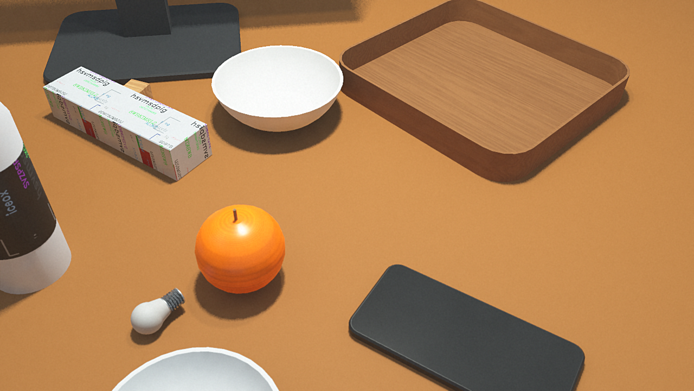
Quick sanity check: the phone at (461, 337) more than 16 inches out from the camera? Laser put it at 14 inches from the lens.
No.

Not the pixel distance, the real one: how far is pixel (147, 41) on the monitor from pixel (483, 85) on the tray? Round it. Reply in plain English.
The 3D distance between pixel (147, 41) on the monitor and pixel (483, 85) on the tray comes to 12 inches.

